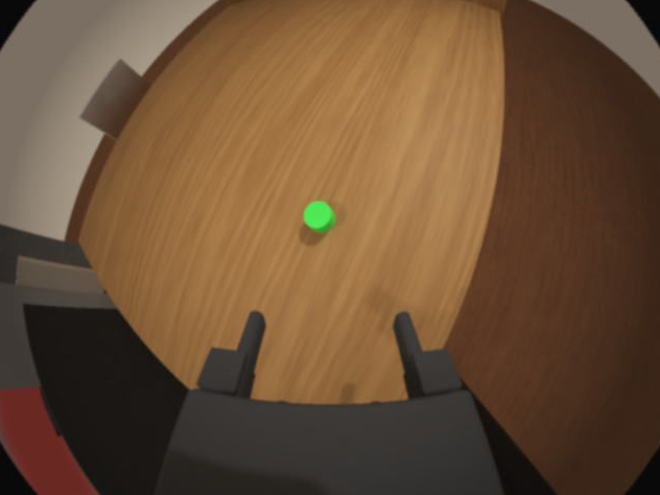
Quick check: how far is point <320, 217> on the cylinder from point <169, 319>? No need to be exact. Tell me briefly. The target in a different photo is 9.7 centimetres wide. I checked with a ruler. Somewhere around 26 centimetres.
